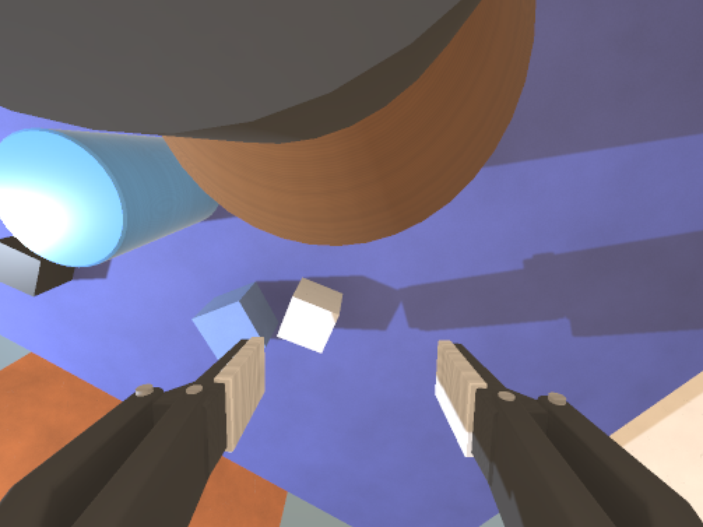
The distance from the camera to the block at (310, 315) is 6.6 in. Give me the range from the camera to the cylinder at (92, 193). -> 4 in
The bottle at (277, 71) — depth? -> 0.4 in
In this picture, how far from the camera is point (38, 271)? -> 6.7 in
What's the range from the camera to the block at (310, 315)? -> 6.6 in
